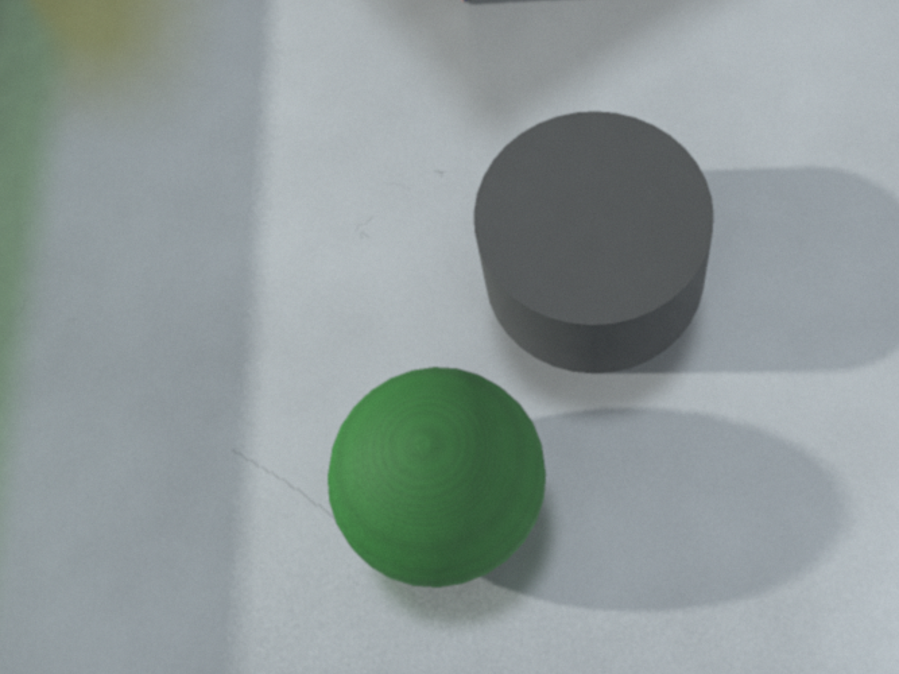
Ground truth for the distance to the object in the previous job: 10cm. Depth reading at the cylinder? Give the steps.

Actual size ~ 4.6 cm
Edges: (481, 264), (713, 218)
Size in the image = sqrt((713 - 481)**2 + (264 - 218)**2) = 237 px
Focal length ~ 1310 px
Depth = focal length * actual size / size in the image = 1310 * 4.6 / 237 = 25.4 cm
